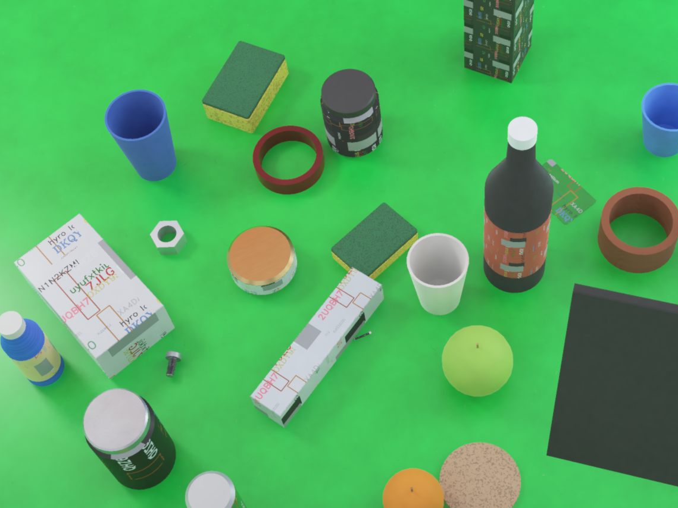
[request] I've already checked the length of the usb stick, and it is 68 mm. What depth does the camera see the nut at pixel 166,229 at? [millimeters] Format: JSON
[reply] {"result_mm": 1557}
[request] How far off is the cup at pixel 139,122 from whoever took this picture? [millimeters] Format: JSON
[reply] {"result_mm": 1586}
